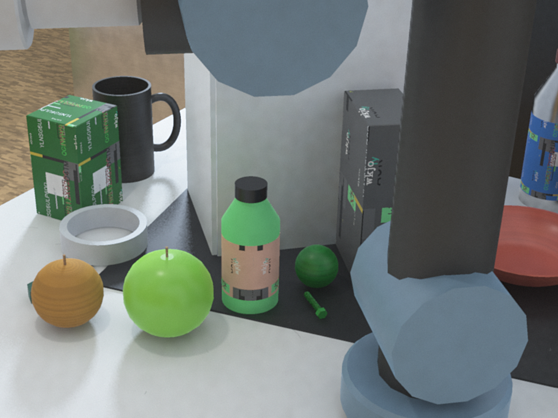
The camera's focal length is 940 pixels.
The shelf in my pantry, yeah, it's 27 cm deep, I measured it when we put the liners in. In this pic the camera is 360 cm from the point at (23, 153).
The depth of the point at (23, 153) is 360 cm.
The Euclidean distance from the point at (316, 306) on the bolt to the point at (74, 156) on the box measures 36 cm.
